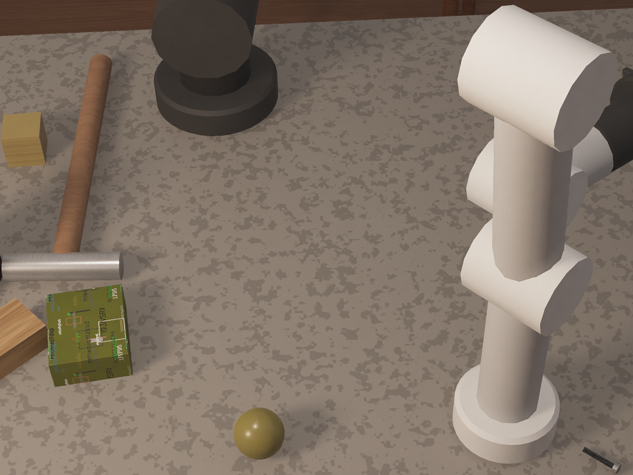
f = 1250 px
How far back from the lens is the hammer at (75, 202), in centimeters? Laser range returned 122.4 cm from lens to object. 122.4 cm
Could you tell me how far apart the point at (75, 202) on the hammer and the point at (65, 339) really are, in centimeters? 17.9 cm
